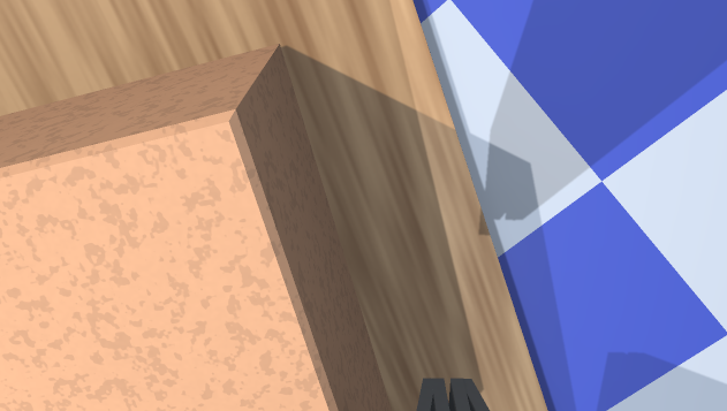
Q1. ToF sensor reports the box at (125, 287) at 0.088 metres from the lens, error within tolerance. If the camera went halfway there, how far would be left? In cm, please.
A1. That comes to 4.4 cm.

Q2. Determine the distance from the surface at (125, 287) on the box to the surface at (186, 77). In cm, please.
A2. 3.4 cm

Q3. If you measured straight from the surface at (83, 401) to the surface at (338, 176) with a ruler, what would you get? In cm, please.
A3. 5.2 cm

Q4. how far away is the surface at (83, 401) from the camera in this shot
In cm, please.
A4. 9.5 cm from the camera.

